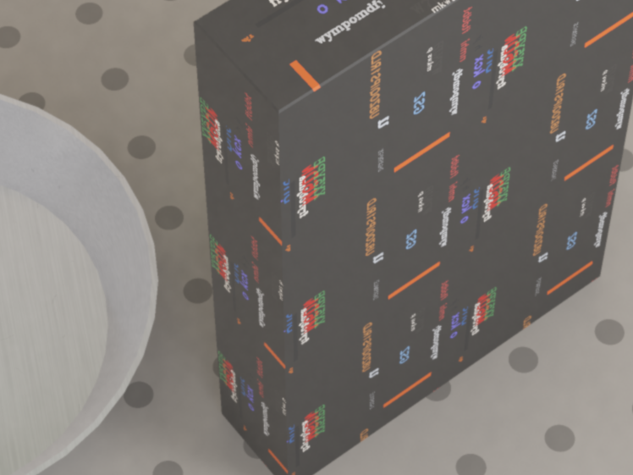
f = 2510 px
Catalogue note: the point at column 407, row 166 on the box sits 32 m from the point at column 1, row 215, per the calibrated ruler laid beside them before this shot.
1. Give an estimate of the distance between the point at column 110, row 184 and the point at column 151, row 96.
9.1 cm
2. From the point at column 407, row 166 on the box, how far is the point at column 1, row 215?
32 m can't be right. It looks like about 31.6 cm.
